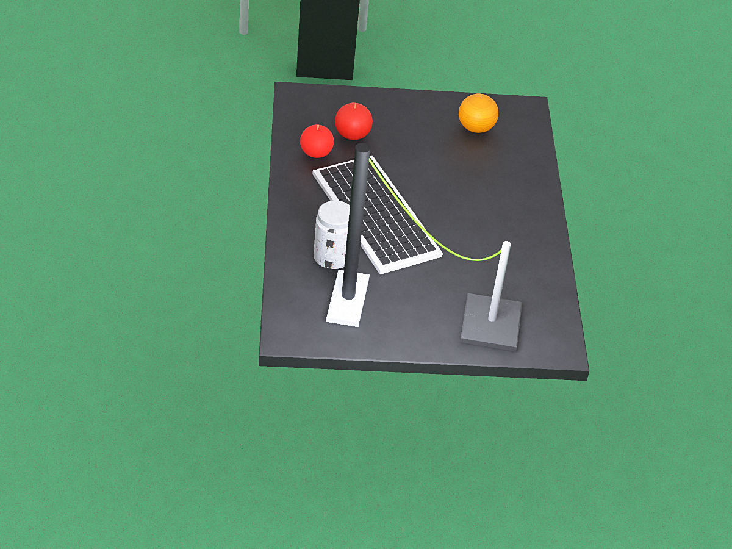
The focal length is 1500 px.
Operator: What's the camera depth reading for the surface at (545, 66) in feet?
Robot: The surface at (545, 66) sits about 15.5 feet away.
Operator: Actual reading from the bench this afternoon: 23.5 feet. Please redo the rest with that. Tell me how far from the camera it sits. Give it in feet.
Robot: You said it's 23.5 feet.
